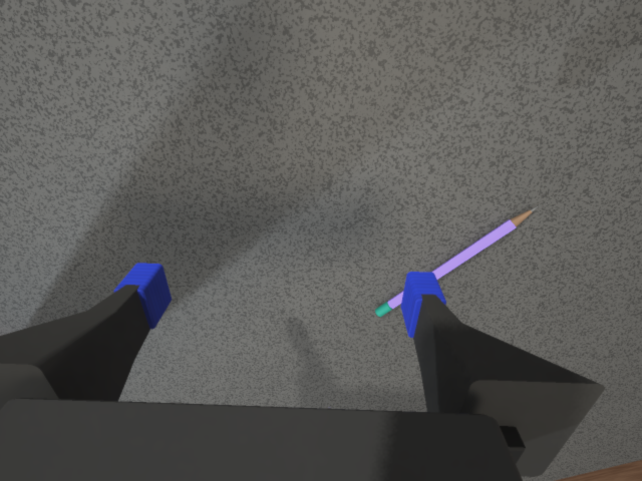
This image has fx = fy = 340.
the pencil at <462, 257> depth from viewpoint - 9.1 in
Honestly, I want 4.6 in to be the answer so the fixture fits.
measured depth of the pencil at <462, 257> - 9.1 in
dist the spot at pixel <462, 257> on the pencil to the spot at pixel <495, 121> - 3.5 in
